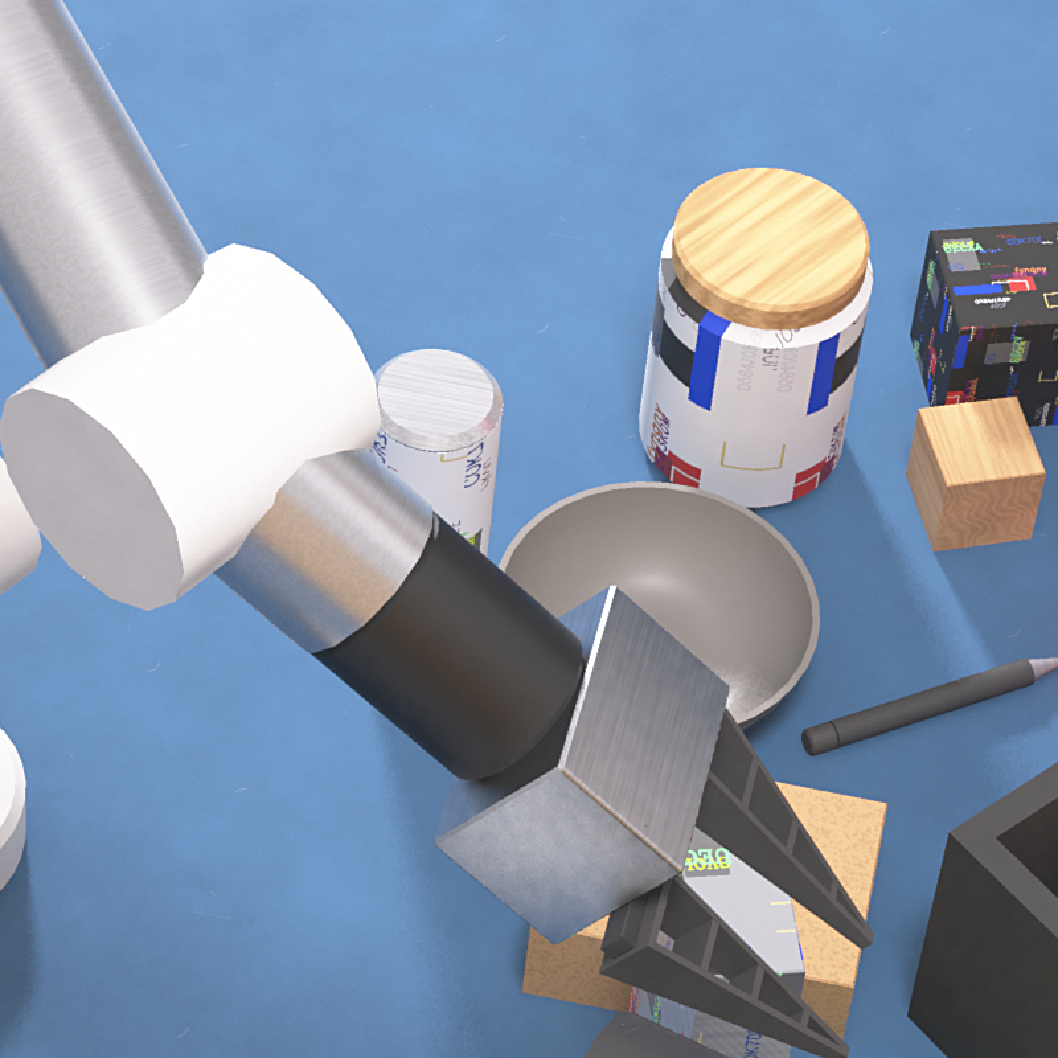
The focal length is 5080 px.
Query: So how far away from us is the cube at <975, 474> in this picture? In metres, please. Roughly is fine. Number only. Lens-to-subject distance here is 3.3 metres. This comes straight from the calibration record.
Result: 3.3
